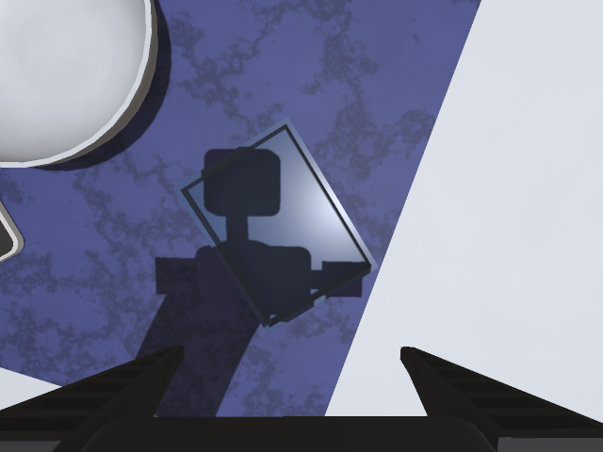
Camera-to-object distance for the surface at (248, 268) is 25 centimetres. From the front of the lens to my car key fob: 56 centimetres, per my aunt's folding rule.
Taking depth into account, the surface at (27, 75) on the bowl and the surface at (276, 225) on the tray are 20.4 centimetres apart.
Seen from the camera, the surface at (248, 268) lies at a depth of 25 centimetres.
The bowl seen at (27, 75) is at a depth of 23.6 centimetres.
